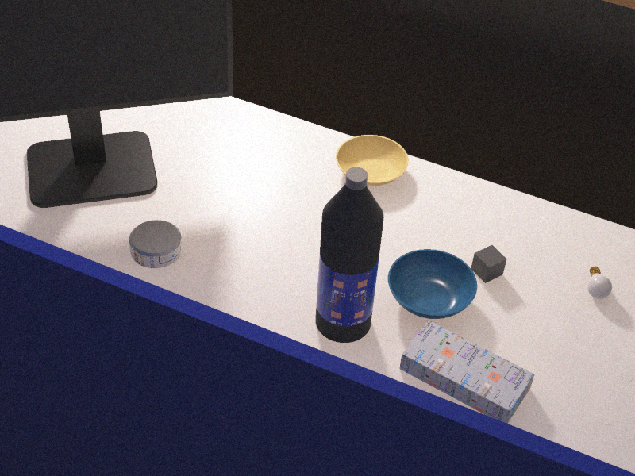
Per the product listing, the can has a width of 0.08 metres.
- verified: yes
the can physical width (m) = 0.08
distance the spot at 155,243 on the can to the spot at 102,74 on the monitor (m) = 0.28
